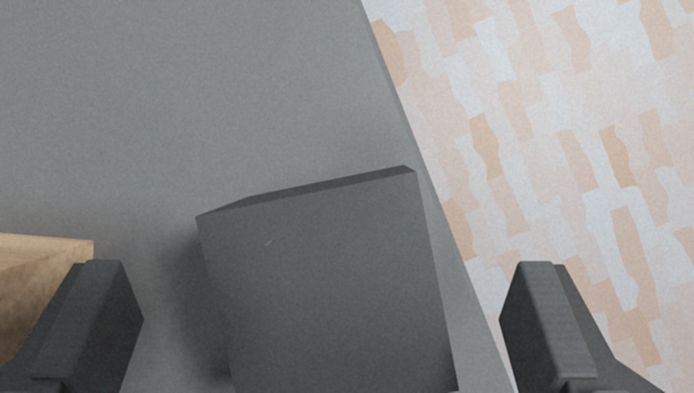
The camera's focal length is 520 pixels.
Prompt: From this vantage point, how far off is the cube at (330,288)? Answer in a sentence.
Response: The distance between the lens and the cube at (330,288) is 12 centimeters.

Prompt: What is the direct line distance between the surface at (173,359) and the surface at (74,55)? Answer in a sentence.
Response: From the surface at (173,359) to the surface at (74,55) it is 10.7 centimeters.

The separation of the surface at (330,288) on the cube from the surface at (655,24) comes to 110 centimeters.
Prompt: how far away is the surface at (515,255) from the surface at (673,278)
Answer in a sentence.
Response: The vector from the surface at (673,278) to the surface at (515,255) has a length of 31.1 centimeters.

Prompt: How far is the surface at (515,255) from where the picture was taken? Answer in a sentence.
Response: The camera is separated from the surface at (515,255) by 103.8 centimeters.

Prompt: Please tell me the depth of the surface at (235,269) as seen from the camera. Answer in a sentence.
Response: The distance from the camera to the surface at (235,269) is 12.5 centimeters.

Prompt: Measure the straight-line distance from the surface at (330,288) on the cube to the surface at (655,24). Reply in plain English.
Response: Straight-line distance, the surface at (330,288) on the cube to the surface at (655,24): 110 centimeters.

